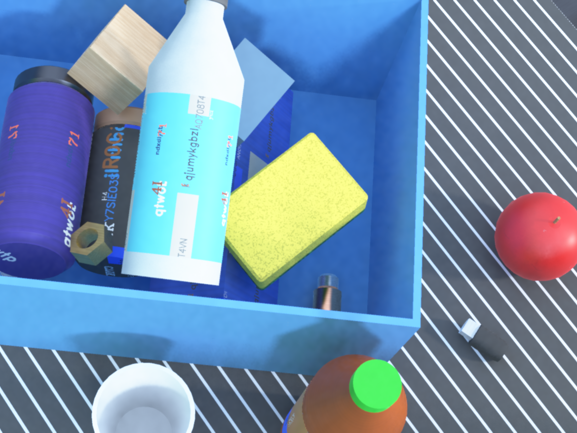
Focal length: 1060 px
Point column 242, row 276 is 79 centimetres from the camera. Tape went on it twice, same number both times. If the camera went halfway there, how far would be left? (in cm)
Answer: That would be 39.5 centimetres.
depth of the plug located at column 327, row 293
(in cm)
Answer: The depth is 85.7 centimetres.
